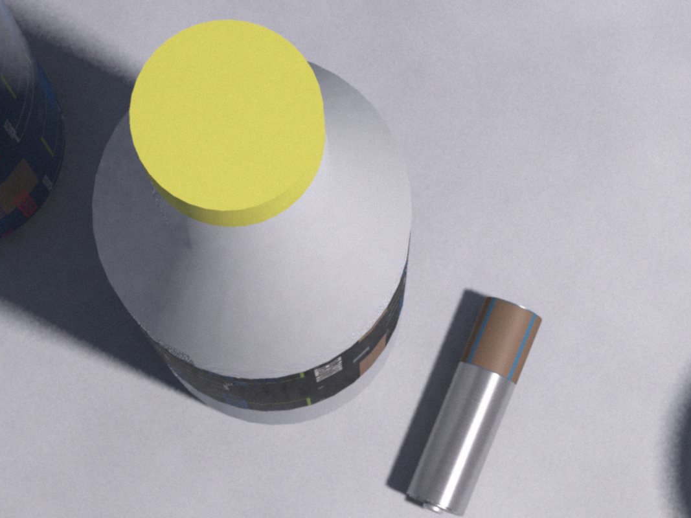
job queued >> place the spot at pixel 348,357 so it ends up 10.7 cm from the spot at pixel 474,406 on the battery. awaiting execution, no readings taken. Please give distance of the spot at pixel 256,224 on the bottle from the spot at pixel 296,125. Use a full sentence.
The spot at pixel 256,224 on the bottle and the spot at pixel 296,125 are 2.5 cm apart.

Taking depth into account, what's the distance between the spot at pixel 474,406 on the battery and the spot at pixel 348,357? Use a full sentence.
As the crow flies, the spot at pixel 474,406 on the battery to the spot at pixel 348,357 is 9.1 cm.

